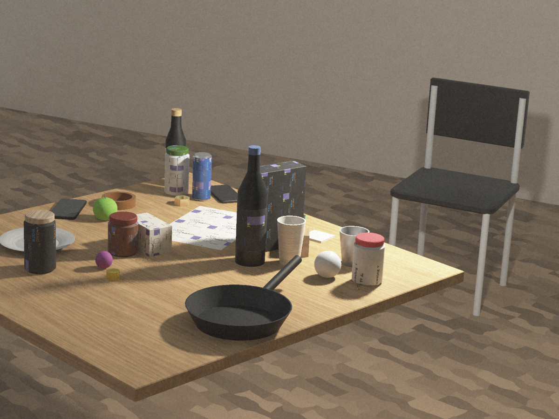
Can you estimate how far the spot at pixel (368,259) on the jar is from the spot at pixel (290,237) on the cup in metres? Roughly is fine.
As the crow flies, the spot at pixel (290,237) on the cup to the spot at pixel (368,259) on the jar is 0.2 meters.

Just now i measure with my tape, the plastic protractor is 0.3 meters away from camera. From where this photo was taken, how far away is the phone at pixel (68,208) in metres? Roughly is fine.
The phone at pixel (68,208) has a depth from the camera of 3.6 meters.

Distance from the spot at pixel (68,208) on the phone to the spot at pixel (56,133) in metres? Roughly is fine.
In the real scene, the spot at pixel (68,208) on the phone and the spot at pixel (56,133) are separated by 4 meters, point to point.

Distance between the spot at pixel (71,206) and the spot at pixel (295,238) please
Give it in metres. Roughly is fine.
The 3D distance between the spot at pixel (71,206) and the spot at pixel (295,238) comes to 0.7 meters.

